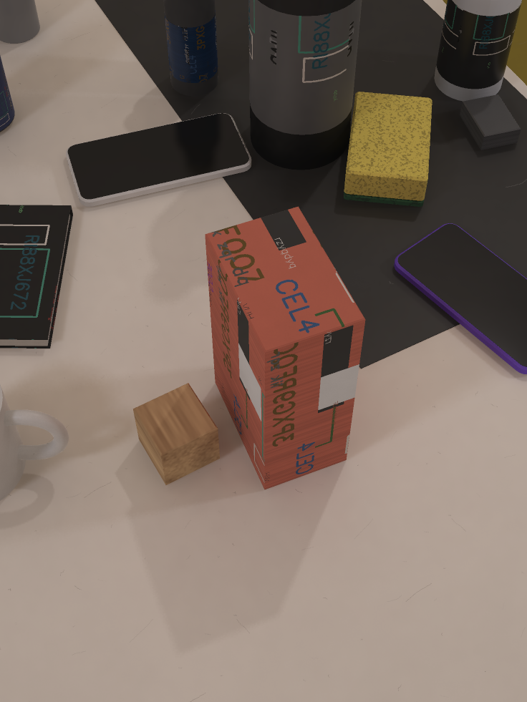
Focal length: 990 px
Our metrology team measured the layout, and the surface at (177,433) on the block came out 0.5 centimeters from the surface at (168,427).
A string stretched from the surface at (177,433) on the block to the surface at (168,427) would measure 0.5 centimeters.
